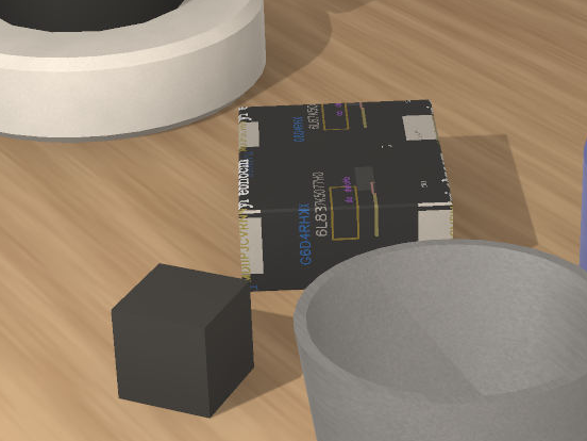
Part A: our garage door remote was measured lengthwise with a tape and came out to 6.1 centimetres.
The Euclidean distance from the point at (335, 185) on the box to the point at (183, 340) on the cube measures 10 centimetres.
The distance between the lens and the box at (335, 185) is 65 centimetres.
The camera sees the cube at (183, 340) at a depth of 57 centimetres.
